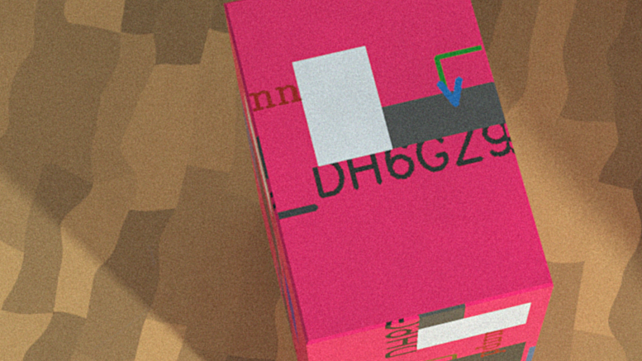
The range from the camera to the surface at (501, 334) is 53 cm.
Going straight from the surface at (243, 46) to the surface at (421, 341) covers 9 cm.
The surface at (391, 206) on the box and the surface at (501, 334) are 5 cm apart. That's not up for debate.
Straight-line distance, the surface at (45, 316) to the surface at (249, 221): 7 cm.
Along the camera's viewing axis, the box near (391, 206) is 45 cm out.
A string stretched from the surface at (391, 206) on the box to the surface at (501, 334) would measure 5 cm.
